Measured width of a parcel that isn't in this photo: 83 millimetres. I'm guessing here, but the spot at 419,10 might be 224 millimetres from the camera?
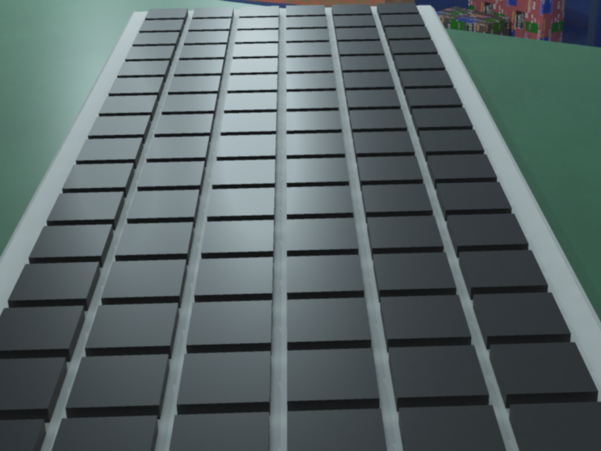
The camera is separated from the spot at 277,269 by 228 millimetres.
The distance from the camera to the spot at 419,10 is 433 millimetres.
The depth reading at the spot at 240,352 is 192 millimetres.
